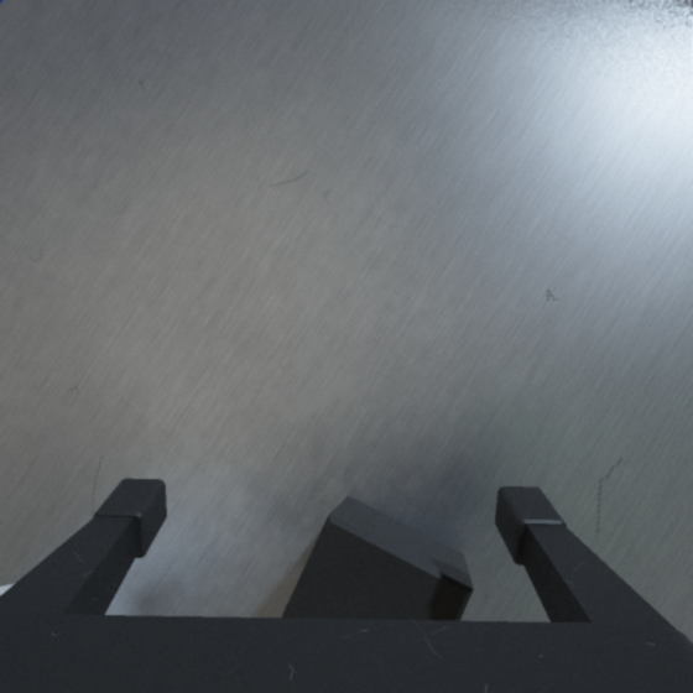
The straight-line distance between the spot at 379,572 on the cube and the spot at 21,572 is 12.2 centimetres.
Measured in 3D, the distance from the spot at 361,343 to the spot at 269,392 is 3.2 centimetres.
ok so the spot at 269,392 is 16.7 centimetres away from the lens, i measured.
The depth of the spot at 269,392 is 16.7 centimetres.
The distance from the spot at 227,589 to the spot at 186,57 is 16.6 centimetres.
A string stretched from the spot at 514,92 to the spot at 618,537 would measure 12.9 centimetres.
